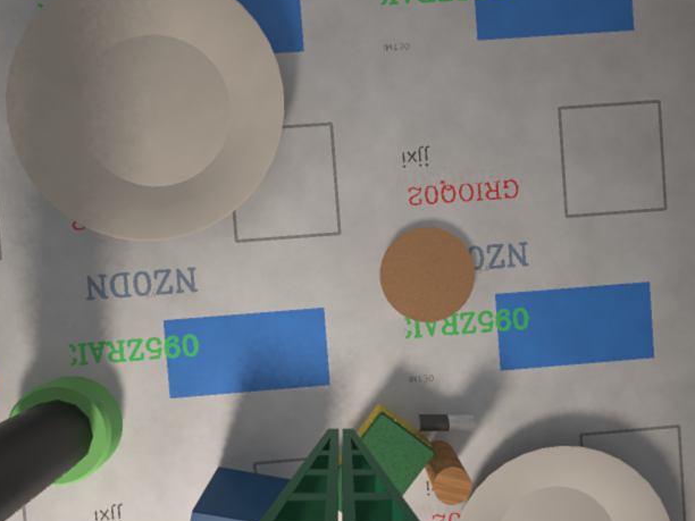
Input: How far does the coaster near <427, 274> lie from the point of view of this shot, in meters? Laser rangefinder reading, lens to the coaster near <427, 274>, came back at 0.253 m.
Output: In camera coordinates, the coaster near <427, 274> has a depth of 0.253 m.
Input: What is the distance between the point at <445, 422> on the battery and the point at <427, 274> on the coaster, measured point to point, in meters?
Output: The 3D distance between the point at <445, 422> on the battery and the point at <427, 274> on the coaster comes to 0.098 m.
